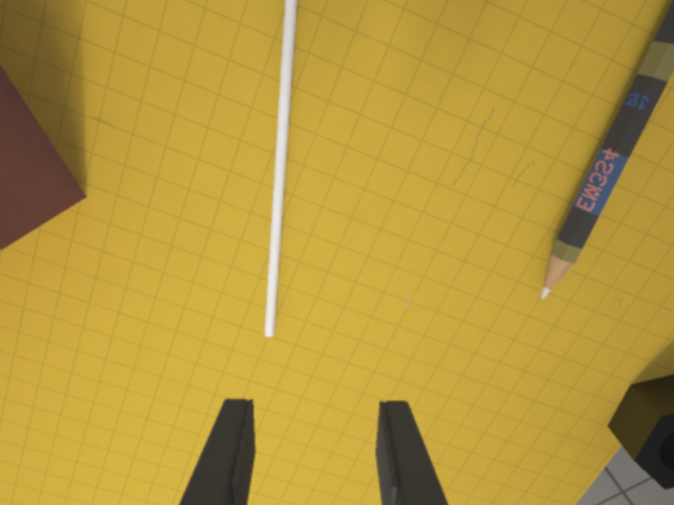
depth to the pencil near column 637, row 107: 13.5 centimetres
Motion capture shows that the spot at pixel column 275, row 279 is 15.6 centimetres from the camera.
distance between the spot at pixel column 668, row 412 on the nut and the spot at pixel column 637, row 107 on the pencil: 9.7 centimetres
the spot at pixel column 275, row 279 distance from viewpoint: 15.6 centimetres
